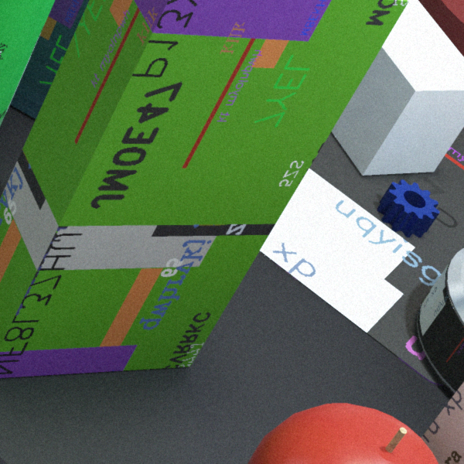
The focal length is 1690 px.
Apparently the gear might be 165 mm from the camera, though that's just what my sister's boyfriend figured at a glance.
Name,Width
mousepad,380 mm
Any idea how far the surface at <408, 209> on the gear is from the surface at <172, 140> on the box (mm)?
Around 241 mm

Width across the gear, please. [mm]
Around 24 mm

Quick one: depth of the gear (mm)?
Around 754 mm

